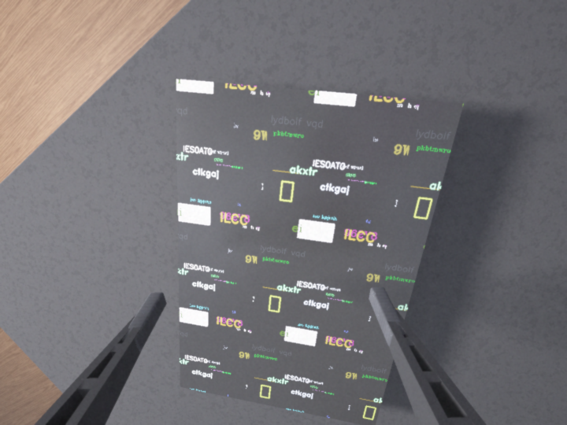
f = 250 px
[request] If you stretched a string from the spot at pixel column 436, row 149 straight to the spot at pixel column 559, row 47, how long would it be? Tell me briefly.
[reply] approx 8.4 cm
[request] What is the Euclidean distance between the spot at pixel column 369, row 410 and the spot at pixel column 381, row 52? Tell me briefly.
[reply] Around 23.4 cm, point to point.
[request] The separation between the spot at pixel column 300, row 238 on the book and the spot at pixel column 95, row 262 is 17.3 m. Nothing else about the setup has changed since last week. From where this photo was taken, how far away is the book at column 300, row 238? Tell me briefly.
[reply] Somewhere near 15 cm.
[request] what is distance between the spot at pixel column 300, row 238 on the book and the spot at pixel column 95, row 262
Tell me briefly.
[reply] It looks closer to 17.3 cm, so I'd double-check that 17.3 m.
